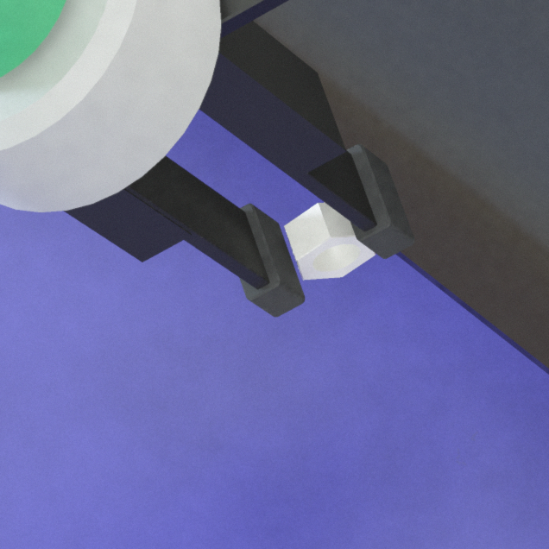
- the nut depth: 96.2 cm.
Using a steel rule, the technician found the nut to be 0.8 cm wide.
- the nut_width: 0.8 cm.
